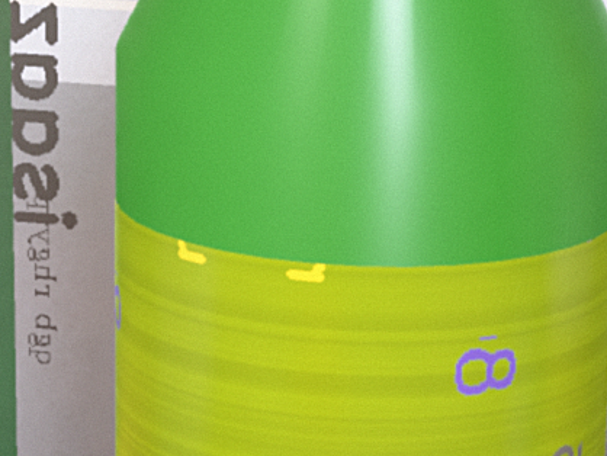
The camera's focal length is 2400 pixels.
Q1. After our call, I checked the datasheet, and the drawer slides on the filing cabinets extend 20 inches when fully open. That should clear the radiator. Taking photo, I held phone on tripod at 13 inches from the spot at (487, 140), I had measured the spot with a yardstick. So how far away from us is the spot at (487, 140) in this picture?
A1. 13 inches

